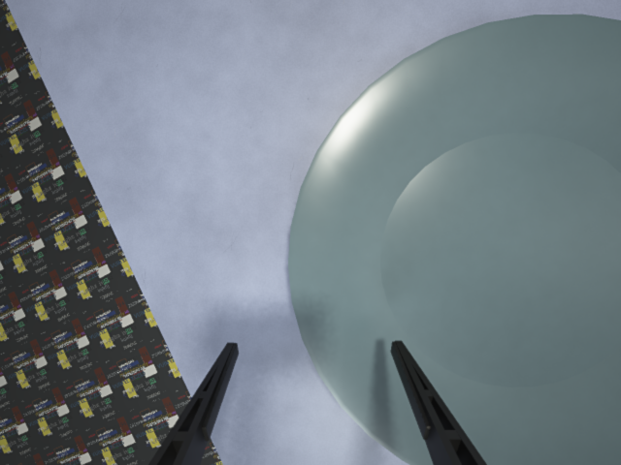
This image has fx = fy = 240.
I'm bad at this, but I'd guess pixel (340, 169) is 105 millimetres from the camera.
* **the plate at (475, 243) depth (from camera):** 136 millimetres
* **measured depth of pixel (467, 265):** 137 millimetres
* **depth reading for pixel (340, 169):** 133 millimetres
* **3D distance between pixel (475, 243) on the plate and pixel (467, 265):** 14 millimetres
